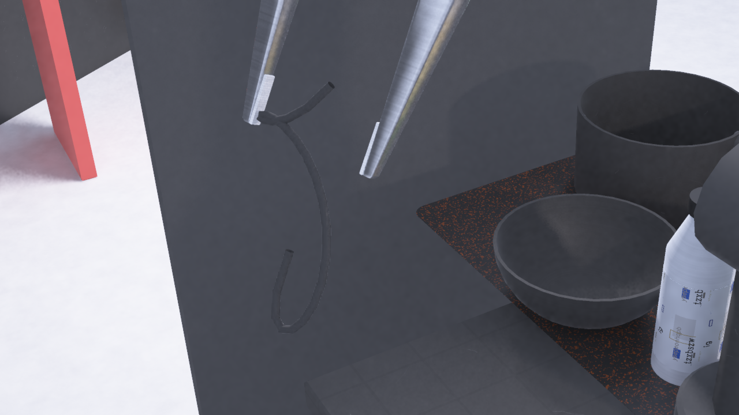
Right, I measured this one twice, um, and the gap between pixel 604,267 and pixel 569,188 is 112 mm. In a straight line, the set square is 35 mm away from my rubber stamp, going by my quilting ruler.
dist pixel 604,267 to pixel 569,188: 112 mm
